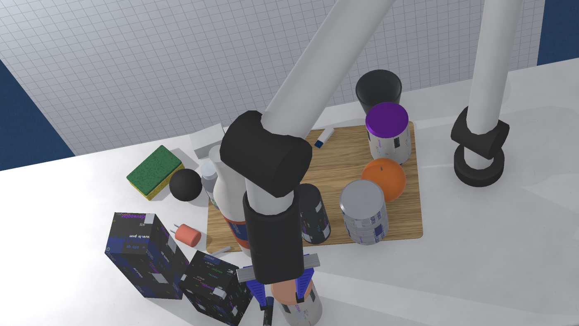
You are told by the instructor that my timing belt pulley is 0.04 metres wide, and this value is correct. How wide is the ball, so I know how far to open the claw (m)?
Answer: 0.06
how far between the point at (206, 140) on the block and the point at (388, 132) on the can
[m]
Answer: 0.36
